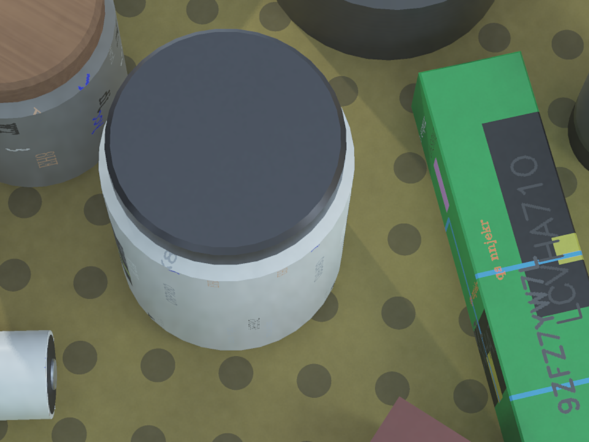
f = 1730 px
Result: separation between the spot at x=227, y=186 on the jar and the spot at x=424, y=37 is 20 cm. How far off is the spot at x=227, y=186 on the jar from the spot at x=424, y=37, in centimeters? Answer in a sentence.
As the crow flies, the spot at x=227, y=186 on the jar to the spot at x=424, y=37 is 20 cm.
